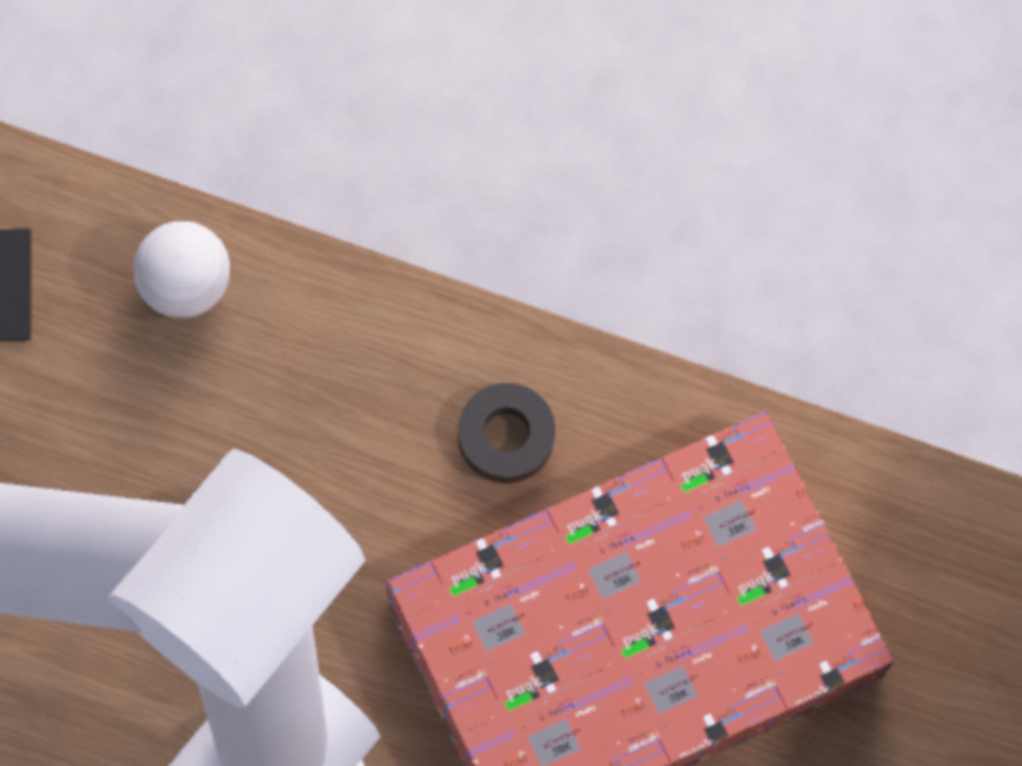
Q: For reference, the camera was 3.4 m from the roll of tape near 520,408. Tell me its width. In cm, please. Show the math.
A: Depth ≈ 340.0 cm (your figure)
Endpoints: (457, 433), (554, 433)
Span in the image = 554 - 457 = 97 px
Focal length ≈ 3880 px
Physical span = depth * span in the image / focal length = 340.0 * 97 / 3880 = 8.5 cm
